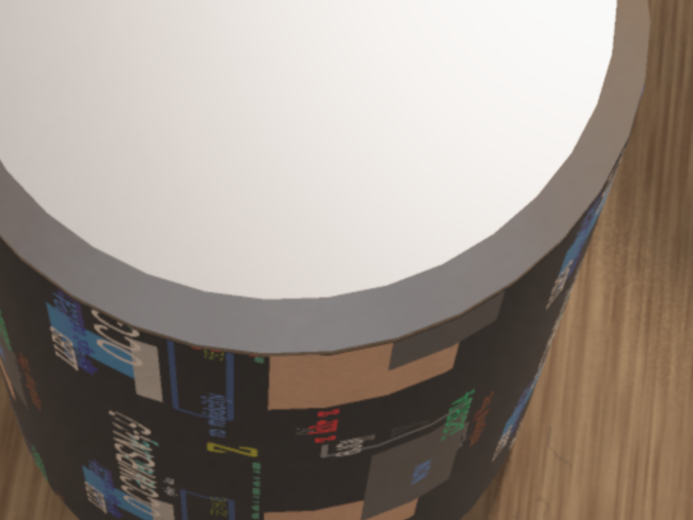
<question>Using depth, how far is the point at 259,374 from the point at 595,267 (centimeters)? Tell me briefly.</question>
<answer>Close to 12.2 centimeters.</answer>
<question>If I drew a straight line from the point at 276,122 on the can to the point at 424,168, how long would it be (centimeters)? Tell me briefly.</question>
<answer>About 1.5 centimeters.</answer>
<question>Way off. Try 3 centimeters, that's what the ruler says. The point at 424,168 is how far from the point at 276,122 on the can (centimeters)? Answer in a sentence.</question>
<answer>No need to estimate: it's 3 centimeters.</answer>
